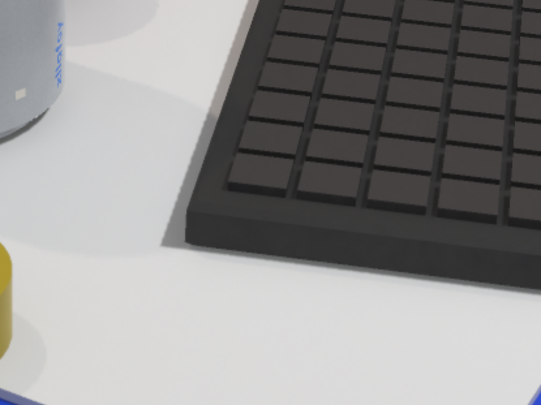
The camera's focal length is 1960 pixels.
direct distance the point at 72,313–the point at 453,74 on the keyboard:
15.9 cm
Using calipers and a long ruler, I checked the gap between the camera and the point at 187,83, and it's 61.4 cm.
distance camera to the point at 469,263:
52.3 cm
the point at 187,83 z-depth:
61.4 cm
